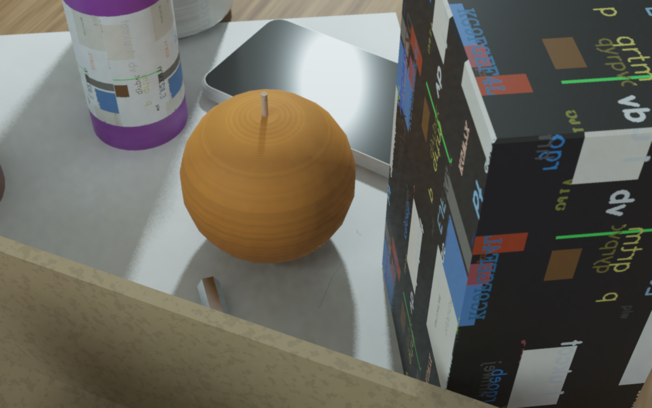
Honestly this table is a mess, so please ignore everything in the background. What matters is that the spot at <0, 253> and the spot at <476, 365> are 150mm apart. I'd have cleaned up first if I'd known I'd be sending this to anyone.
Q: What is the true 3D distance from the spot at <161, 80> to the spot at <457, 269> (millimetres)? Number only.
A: 212
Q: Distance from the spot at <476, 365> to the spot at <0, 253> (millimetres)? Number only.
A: 150
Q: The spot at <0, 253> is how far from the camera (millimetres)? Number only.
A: 281
